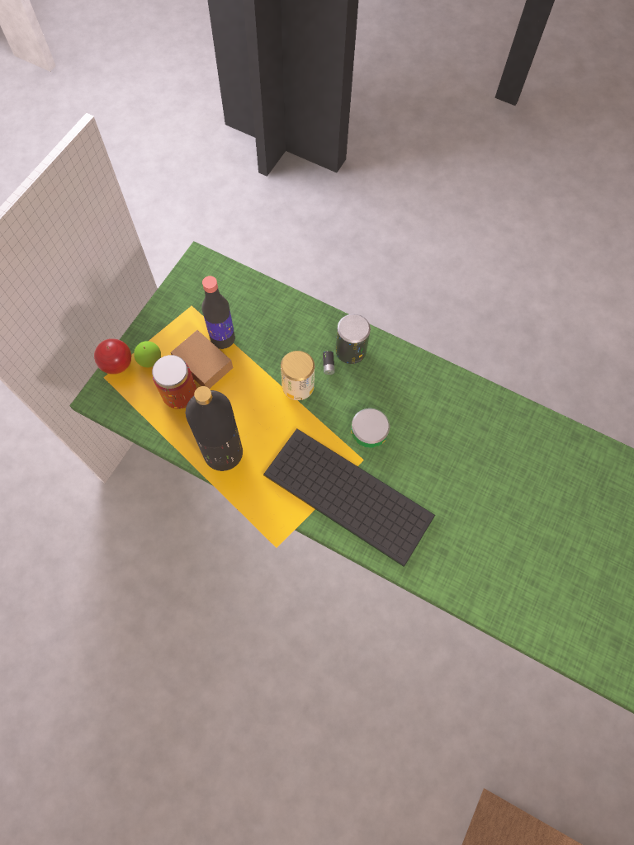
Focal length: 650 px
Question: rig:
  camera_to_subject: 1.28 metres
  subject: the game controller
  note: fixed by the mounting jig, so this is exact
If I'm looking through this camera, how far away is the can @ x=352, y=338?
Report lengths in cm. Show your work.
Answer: Physical span ≈ 7.0 cm
Opposite edges: (337, 337), (368, 340)
Apparent span = √((368 − 337)² + (340 − 337)²) = 31 px
Depth = focal length × physical span / apparent span = 650 × 7.0 / 31 = 146.8 cm
